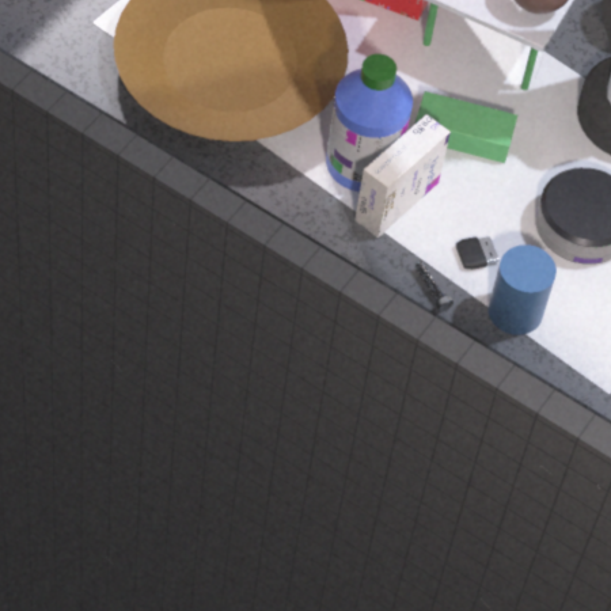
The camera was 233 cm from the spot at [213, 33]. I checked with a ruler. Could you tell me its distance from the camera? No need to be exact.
233 cm

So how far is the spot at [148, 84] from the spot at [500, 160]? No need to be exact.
36 cm

